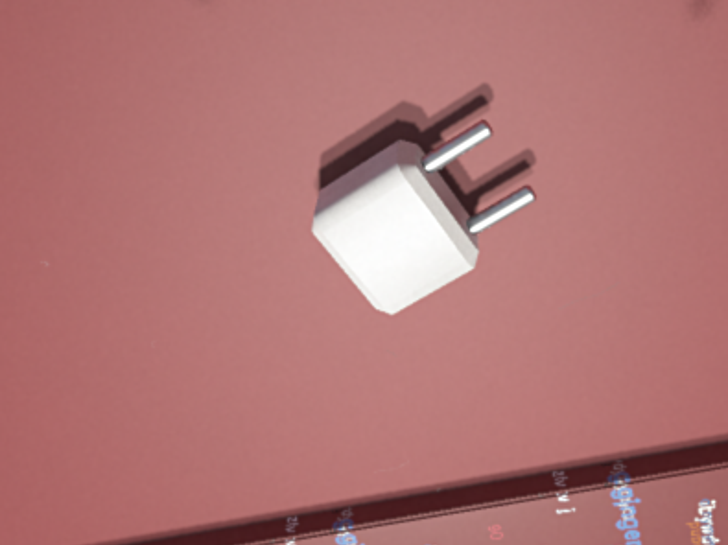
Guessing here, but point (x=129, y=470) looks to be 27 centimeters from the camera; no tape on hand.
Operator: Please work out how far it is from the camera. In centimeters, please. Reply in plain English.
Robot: That's 28 centimeters.
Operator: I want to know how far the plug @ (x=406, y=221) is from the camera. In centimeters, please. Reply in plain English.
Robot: About 21 centimeters.
